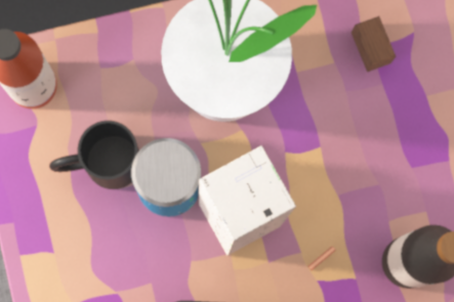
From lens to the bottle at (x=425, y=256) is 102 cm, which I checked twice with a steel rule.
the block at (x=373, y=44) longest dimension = 6 cm.
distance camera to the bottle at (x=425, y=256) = 102 cm.
